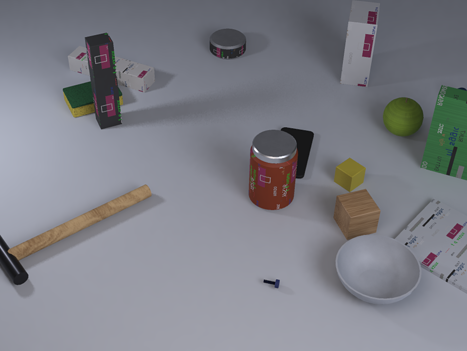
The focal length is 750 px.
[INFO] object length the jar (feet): 0.5
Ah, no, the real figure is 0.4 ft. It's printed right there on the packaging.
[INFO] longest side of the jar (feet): 0.4
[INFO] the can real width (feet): 0.2
